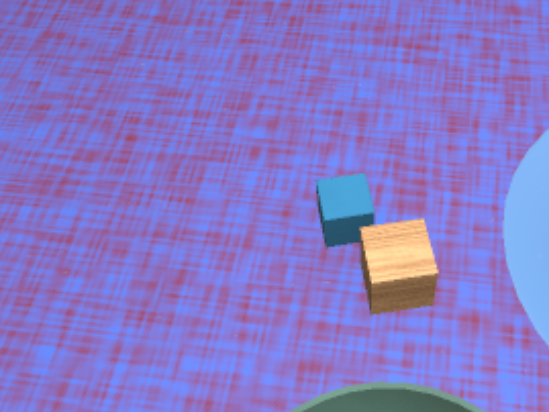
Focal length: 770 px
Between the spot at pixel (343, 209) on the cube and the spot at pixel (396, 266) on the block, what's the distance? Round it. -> 5 cm
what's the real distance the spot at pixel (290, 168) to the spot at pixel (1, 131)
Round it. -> 19 cm
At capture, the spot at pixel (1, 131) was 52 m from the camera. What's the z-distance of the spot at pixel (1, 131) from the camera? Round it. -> I think there's been a mix-up: it looks like 52 cm, not 52 m.
